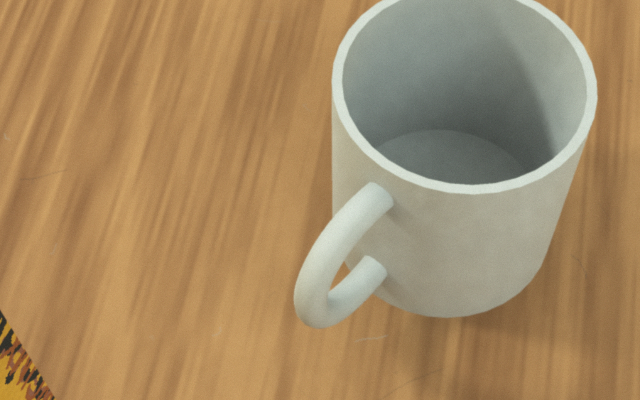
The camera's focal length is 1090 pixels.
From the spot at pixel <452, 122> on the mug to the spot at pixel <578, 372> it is 4 in.
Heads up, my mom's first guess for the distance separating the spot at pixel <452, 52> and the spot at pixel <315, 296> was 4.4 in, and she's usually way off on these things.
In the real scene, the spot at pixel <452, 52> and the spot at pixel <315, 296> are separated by 4.1 in, point to point.
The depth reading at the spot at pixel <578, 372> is 14 in.
